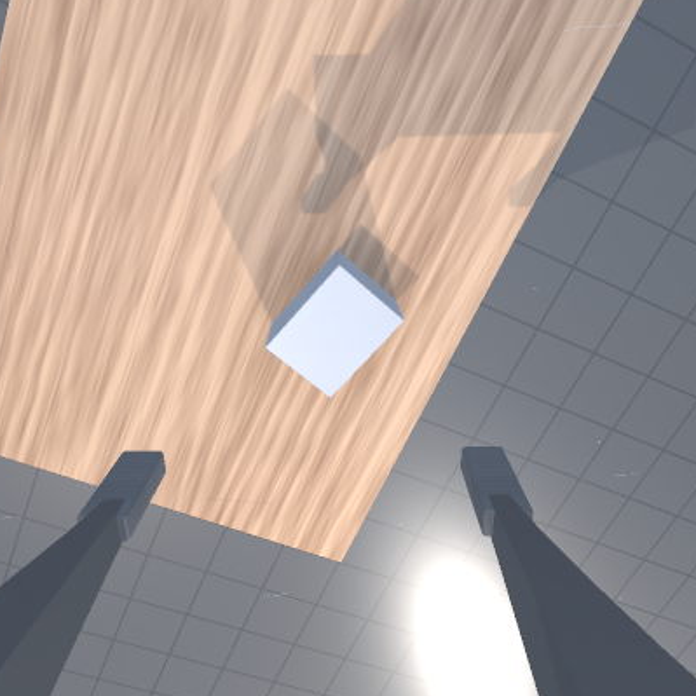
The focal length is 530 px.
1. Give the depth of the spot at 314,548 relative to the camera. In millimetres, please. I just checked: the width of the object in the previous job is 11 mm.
Around 309 millimeters.
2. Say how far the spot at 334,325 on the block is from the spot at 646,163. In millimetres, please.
Somewhere around 160 millimeters.
